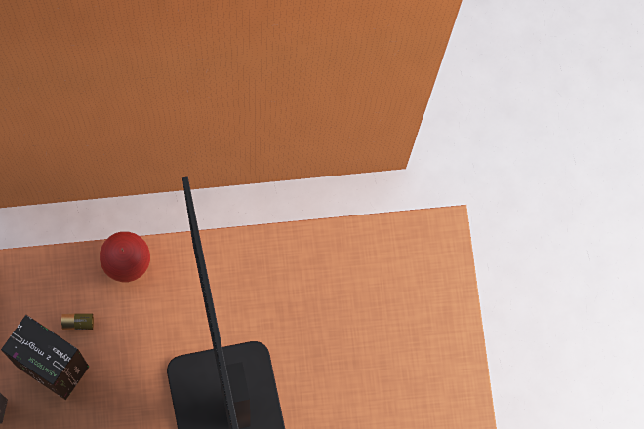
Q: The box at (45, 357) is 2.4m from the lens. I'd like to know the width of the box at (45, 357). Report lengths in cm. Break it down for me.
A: Depth = 240.0 cm (from the question)
Opposite edges: (32, 376), (59, 337)
Apparent size = sqrt((59 - 32)^2 + (376 - 337)^2) = 47 px
Focal length ≈ 1360 px
Physical size = depth * apparent size / focal length = 240.0 * 47 / 1360 = 8.3 cm
